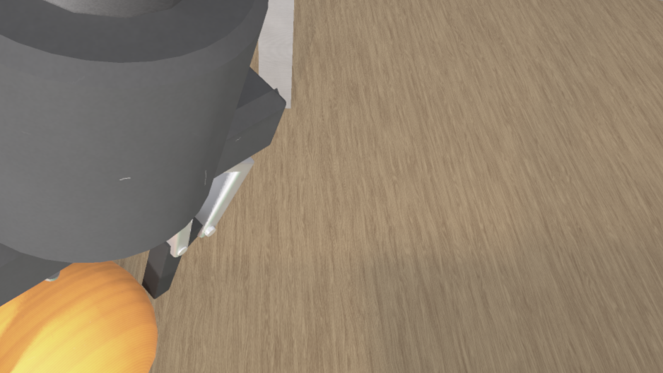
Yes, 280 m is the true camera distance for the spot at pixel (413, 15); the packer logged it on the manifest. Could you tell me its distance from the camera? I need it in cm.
I think there's been a mix-up: it looks like 277.9 centimeters, not 280 m.

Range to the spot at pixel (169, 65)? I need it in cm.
11.5 centimeters

